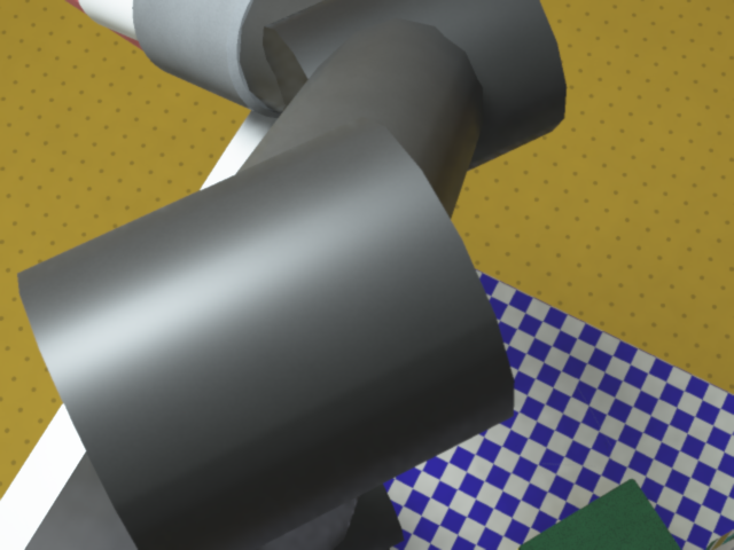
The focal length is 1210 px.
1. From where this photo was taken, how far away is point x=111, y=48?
69 inches.
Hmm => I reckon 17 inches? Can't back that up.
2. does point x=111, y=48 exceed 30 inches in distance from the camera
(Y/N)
Y.
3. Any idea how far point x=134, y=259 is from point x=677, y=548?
23 inches.
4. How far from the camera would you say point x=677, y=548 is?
31 inches.
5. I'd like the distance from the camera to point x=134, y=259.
11 inches.
